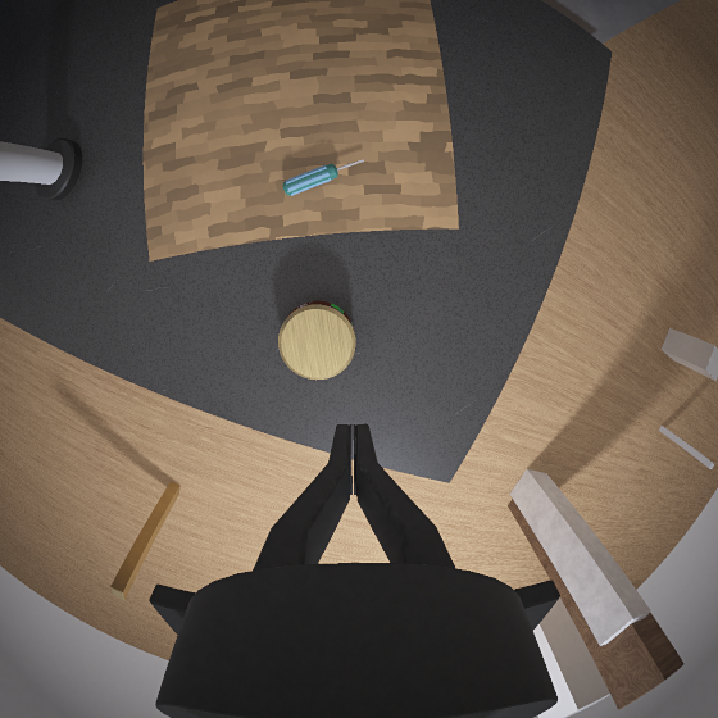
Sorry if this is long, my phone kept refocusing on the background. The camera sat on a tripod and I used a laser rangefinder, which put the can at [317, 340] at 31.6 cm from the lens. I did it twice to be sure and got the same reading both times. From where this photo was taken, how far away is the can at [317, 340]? 31.6 cm
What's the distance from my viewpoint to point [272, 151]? 28.3 cm
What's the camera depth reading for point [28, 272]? 29 cm
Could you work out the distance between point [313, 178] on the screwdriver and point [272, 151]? 5.8 cm
